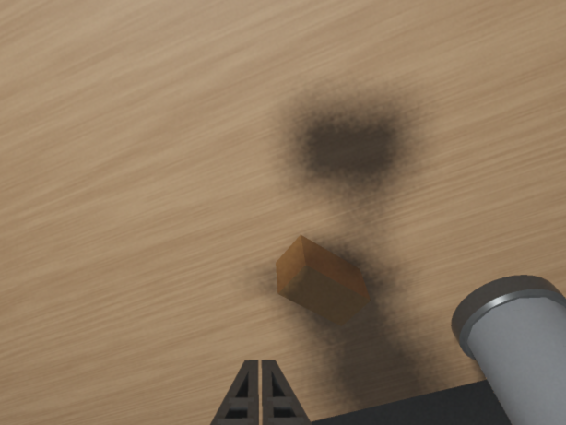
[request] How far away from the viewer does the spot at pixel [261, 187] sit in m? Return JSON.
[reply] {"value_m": 0.268}
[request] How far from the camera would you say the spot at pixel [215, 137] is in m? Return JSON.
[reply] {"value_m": 0.248}
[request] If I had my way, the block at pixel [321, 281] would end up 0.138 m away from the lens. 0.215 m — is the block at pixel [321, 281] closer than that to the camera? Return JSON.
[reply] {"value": false}
